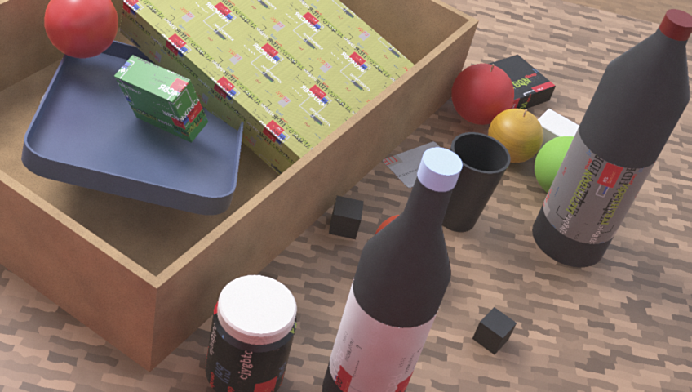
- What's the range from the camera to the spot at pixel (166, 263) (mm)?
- 974mm
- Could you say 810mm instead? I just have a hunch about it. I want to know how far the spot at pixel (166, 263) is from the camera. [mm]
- 974mm
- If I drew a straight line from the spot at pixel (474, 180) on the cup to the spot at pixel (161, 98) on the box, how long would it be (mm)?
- 341mm
